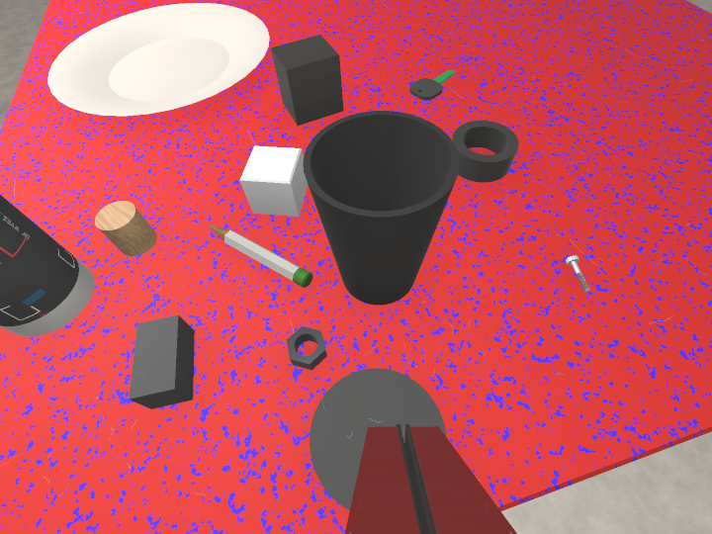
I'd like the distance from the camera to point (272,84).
35.4 centimeters.

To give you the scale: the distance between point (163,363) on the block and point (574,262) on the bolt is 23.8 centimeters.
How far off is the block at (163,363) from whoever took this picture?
18.3 centimeters.

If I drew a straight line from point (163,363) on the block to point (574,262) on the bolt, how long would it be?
23.8 centimeters.

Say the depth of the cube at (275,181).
23.4 centimeters.

